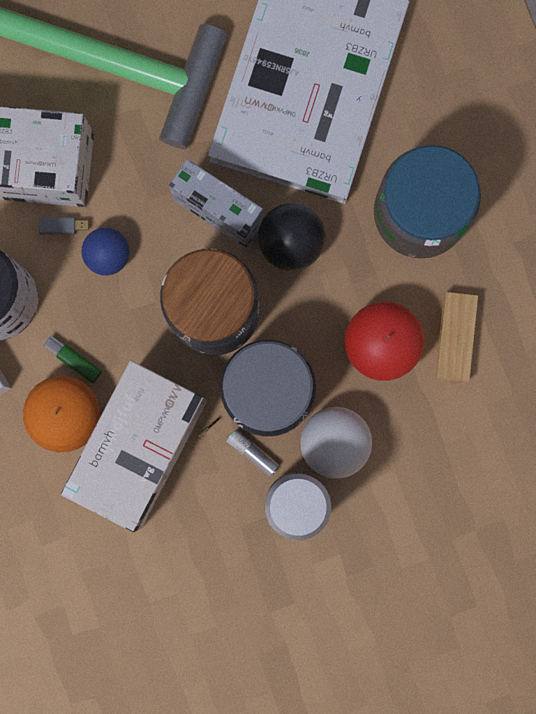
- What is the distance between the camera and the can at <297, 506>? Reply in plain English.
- About 1120 mm.
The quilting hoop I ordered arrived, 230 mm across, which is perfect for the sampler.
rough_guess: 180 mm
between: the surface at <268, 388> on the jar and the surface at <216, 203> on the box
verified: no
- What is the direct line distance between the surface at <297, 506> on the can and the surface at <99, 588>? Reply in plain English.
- Looks like 233 mm.
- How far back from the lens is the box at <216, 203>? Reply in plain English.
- It's about 1199 mm away.
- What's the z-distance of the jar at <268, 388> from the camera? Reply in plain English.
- Depth: 1166 mm.
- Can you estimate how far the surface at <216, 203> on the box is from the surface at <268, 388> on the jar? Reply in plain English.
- Around 166 mm, point to point.
